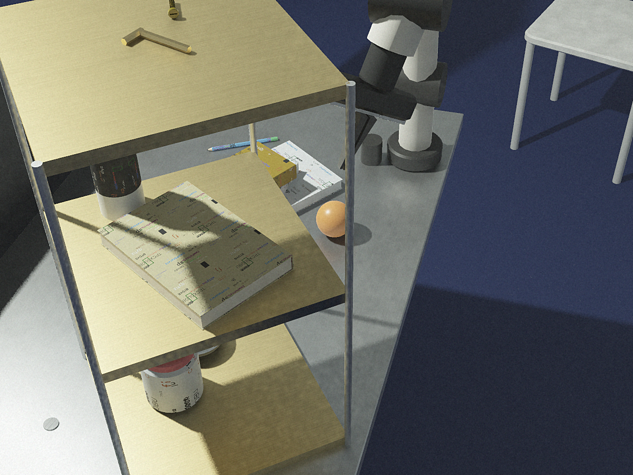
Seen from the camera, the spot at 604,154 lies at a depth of 124 inches.
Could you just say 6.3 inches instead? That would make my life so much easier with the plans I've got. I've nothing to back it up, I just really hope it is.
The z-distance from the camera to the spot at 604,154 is 124 inches.
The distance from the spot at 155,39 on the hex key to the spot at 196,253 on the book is 10.7 inches.
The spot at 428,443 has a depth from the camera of 88.3 inches.
